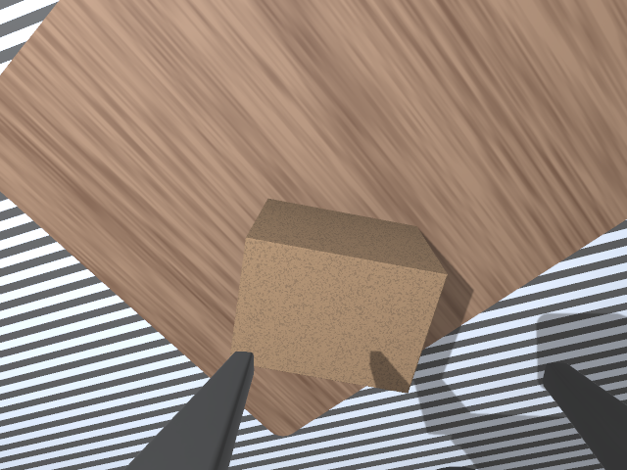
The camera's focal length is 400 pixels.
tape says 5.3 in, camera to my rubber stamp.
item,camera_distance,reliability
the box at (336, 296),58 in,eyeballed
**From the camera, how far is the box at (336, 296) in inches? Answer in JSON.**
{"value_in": 8.8}

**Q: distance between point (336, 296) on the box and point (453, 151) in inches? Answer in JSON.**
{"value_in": 5.3}

